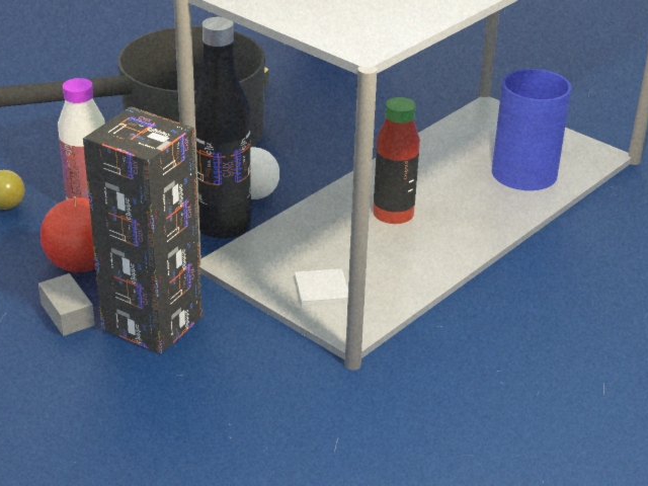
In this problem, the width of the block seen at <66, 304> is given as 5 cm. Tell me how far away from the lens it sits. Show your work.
Actual size ≈ 5.0 cm, as given
Edge pixels: (50, 315), (82, 293)
Size in pixels = √((82 − 50)² + (315 − 293)²) = 39 px
Focal length ≈ 1240 px
Distance = focal length × actual size ÷ size in pixels = 1240 × 5.0 ÷ 39 = 159.0 cm
